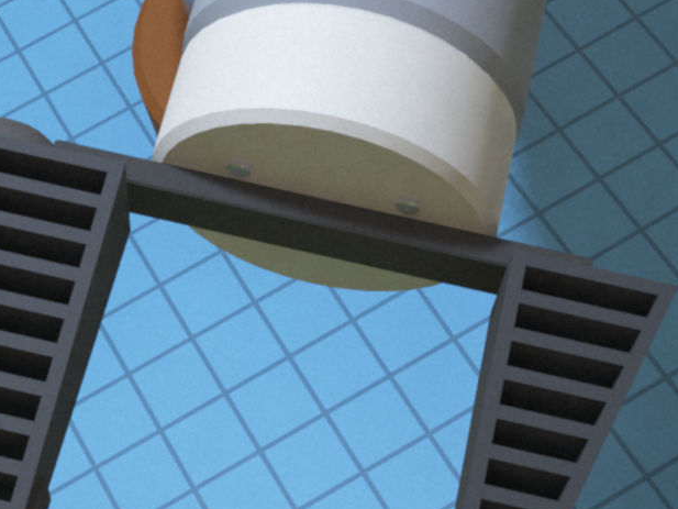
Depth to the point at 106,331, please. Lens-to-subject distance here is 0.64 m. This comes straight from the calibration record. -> The depth is 0.64 m.
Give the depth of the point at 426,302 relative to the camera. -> That's 0.63 m.
